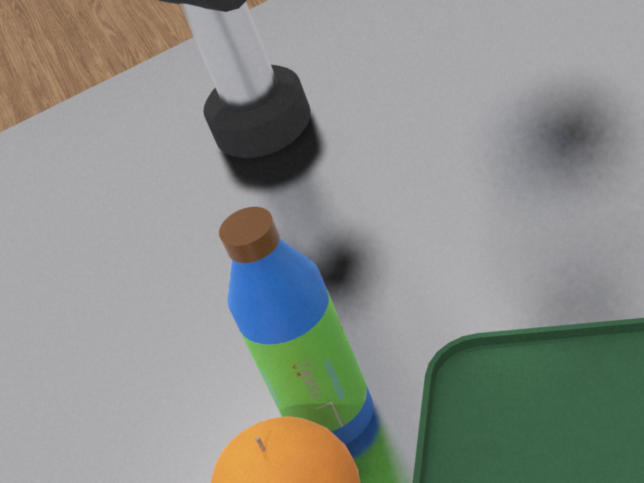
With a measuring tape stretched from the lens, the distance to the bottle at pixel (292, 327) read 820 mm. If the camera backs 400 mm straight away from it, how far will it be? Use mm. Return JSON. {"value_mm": 1220}
